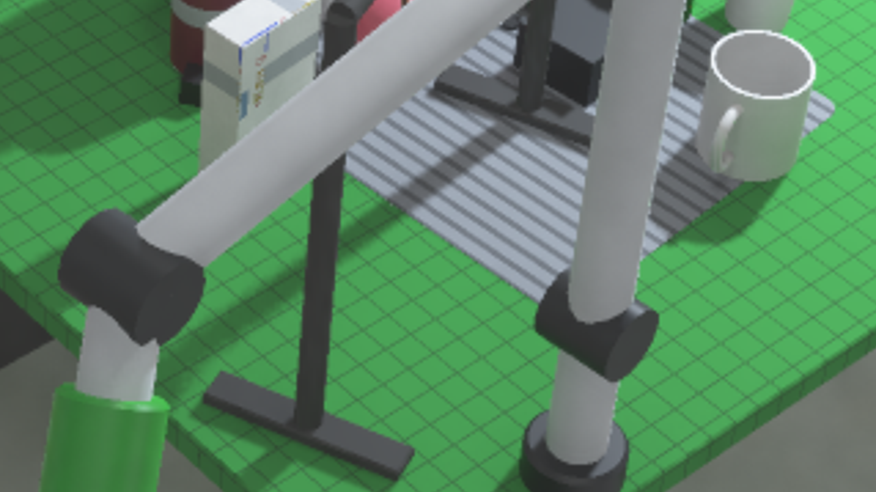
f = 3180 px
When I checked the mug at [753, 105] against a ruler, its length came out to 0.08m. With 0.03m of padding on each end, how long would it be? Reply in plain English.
It works out to 0.14m.

